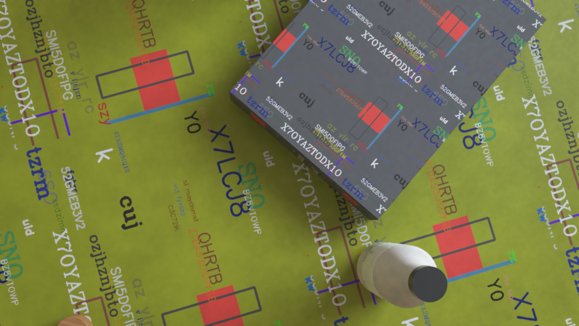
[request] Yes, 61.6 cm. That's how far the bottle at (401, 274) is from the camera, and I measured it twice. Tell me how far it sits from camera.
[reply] 61.6 cm.
